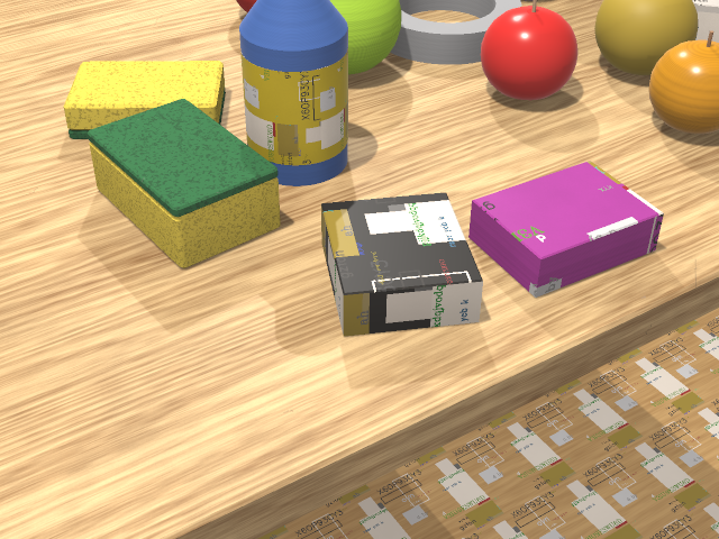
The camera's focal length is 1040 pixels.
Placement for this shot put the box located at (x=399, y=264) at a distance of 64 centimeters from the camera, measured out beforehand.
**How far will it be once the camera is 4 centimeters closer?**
That would be 60 centimeters.

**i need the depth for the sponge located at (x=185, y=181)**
The camera depth at the sponge located at (x=185, y=181) is 68.4 centimeters.

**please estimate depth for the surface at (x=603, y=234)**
The camera depth at the surface at (x=603, y=234) is 67 centimeters.

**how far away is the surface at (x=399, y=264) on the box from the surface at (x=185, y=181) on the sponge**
The segment joining the surface at (x=185, y=181) on the sponge and the surface at (x=399, y=264) on the box has a length of 15.6 centimeters.

